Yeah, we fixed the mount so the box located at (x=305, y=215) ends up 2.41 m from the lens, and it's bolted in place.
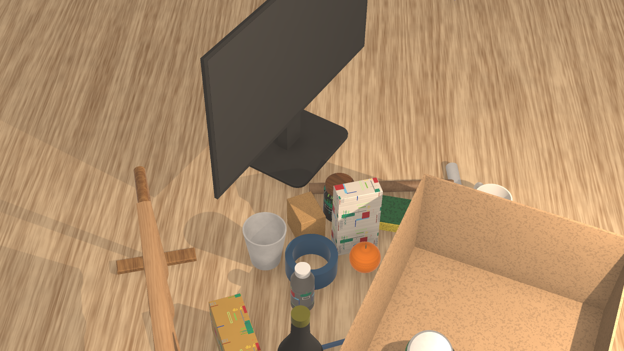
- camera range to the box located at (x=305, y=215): 2.41 m.
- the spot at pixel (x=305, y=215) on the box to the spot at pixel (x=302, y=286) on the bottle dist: 0.24 m.
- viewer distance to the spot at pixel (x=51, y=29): 3.12 m.
